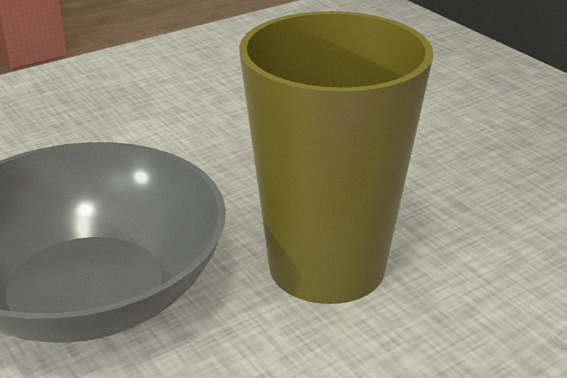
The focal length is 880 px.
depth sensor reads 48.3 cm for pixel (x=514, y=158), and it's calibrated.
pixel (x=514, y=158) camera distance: 48.3 cm
